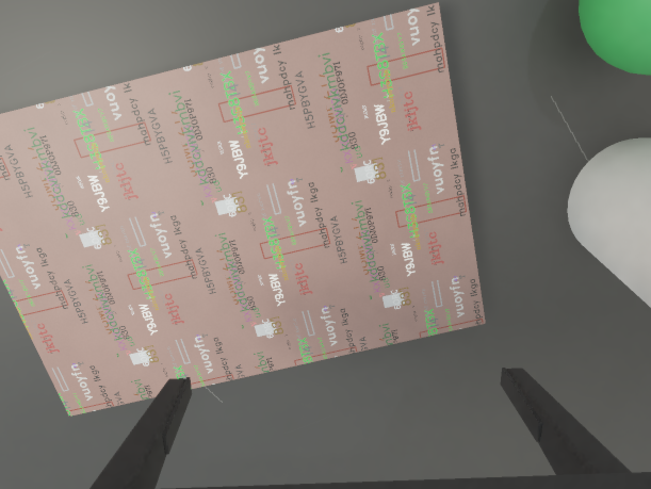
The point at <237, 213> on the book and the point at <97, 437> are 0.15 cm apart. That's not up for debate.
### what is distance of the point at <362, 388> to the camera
The depth is 0.257 meters.

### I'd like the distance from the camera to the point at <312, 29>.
That's 0.201 meters.

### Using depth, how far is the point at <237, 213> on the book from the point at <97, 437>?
0.15 cm can't be right. It looks like about 0.15 meters.

